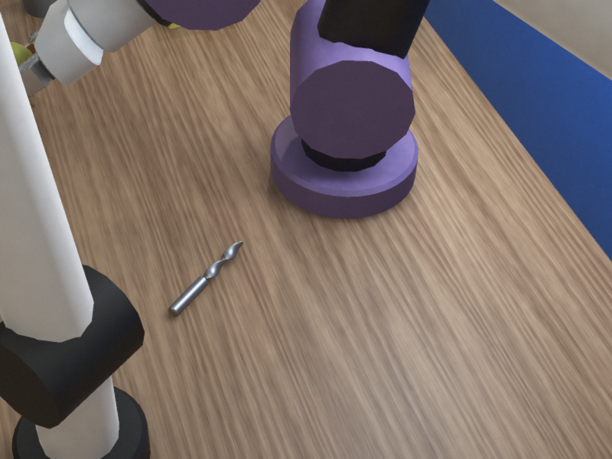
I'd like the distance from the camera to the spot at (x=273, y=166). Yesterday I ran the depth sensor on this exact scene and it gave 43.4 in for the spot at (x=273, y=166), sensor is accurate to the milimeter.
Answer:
43.4 in
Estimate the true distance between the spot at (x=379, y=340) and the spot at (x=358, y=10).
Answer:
approximately 12 in
